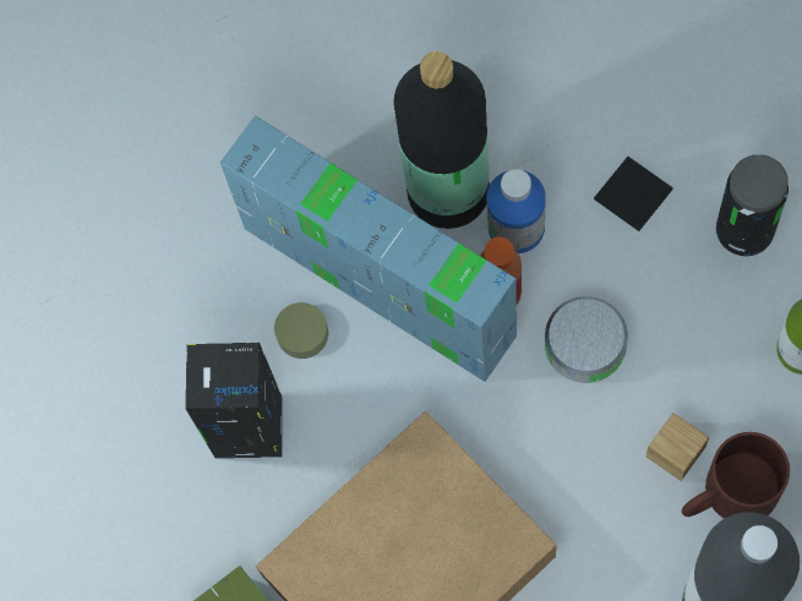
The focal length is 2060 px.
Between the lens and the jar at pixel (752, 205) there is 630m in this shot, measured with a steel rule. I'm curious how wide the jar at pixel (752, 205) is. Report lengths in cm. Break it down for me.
630m can't be right, so I'll go by the picture.
Distance from the camera ≈ 204.9 cm
Endpoints: (722, 197), (780, 212)
Apparent size = sqrt((780 - 722)^2 + (212 - 197)^2) = 60 px
Actual size = distance from the camera * apparent size / focal length = 204.9 * 60 / 2060 = 6.0 cm
